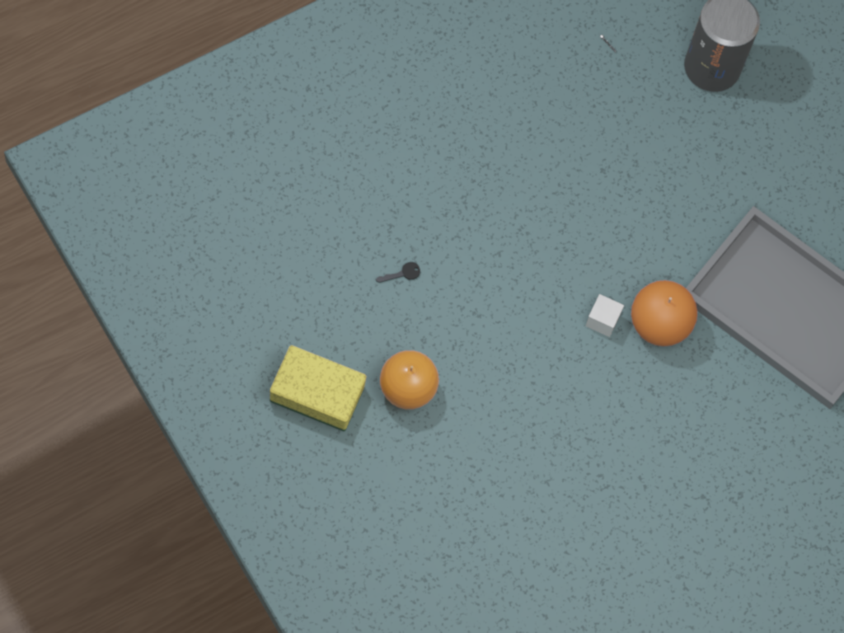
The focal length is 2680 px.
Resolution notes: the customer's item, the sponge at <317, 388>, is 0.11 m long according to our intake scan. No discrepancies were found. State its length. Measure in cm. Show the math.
Real span ≈ 11.0 cm (as stated)
Answer: 11.0 cm
